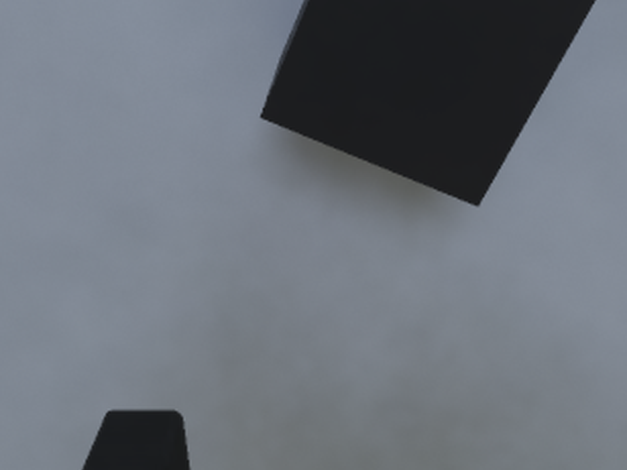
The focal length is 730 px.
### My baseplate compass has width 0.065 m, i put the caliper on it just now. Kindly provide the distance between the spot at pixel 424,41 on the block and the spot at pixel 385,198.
About 0.081 m.

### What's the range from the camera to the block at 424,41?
About 0.148 m.

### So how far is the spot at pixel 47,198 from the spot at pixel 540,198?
About 0.151 m.

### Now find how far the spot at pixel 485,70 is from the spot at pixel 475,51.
About 0.005 m.

